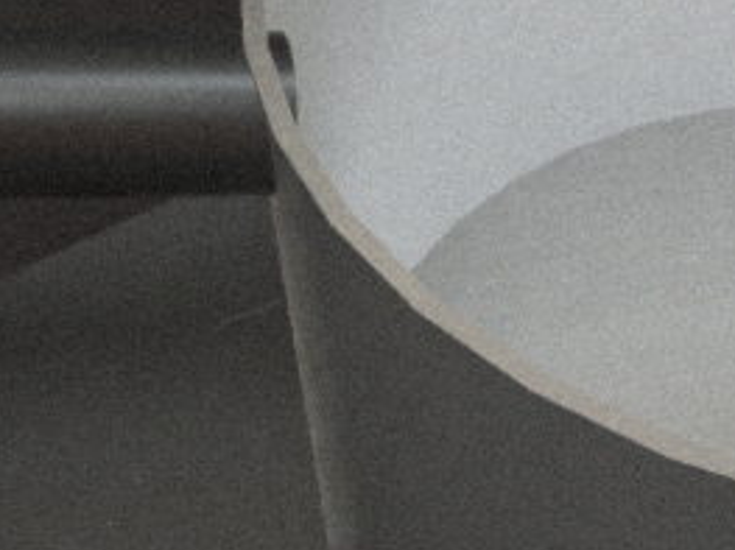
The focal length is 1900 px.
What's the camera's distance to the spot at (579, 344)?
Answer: approximately 35.8 centimetres
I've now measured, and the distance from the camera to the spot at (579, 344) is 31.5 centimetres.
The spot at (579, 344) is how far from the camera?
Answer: 31.5 centimetres
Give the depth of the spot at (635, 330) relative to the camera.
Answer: approximately 31.6 centimetres
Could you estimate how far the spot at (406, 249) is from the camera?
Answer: approximately 32.5 centimetres
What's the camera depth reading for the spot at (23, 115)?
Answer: approximately 21.2 centimetres
